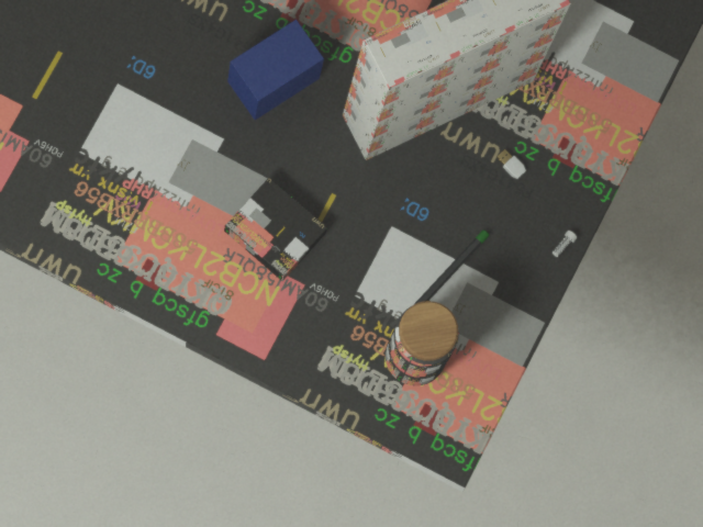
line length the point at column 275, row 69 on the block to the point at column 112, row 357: 87 cm
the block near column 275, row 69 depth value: 314 cm
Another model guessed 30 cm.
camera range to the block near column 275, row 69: 314 cm
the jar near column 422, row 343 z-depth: 301 cm
